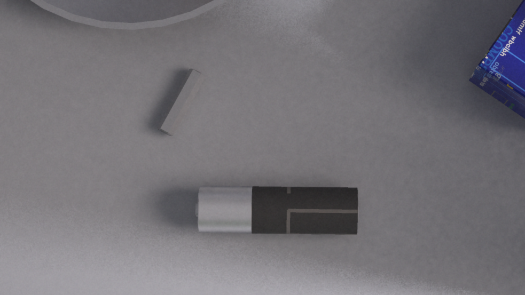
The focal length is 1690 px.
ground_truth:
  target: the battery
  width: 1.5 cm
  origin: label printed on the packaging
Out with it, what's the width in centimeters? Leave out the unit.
1.5

